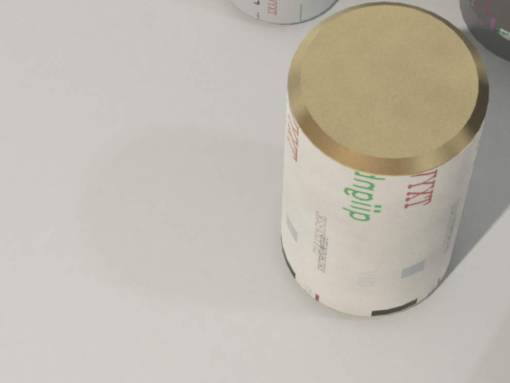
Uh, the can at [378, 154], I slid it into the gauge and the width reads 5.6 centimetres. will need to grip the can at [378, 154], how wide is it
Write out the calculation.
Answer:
True size = 5.6 cm (from the question)
No estimate is needed, so the answer is 5.6 cm.
